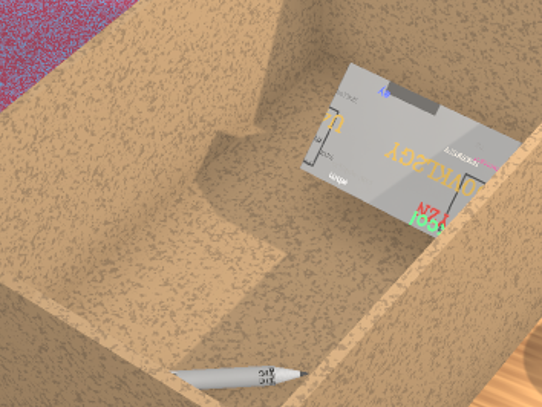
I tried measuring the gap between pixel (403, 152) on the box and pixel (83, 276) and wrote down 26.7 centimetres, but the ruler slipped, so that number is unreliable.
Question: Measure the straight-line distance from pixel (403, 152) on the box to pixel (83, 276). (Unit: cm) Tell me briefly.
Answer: It's about 22 cm.

